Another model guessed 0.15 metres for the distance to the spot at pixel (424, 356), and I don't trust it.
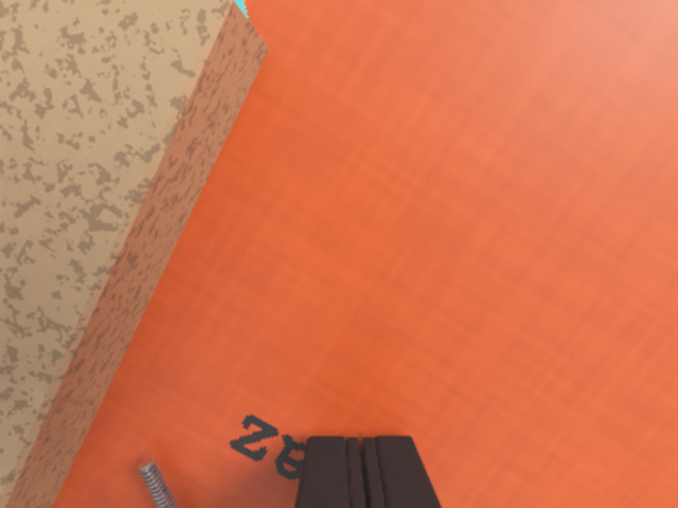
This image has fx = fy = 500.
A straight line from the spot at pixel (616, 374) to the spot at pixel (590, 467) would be 0.02 metres long.
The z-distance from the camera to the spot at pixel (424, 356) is 0.09 metres.
